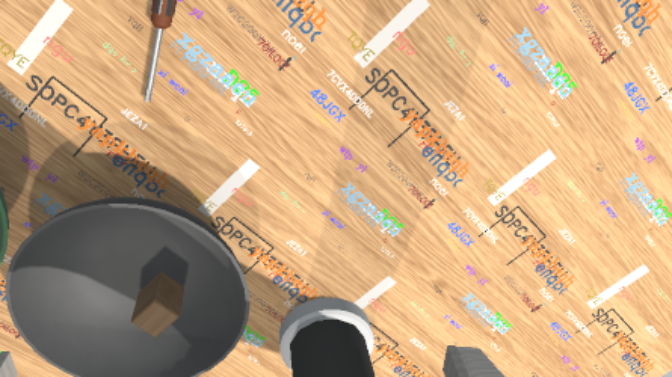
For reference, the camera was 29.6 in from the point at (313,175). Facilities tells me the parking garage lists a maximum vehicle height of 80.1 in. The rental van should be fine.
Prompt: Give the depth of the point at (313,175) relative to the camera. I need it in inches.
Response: 29.6 in

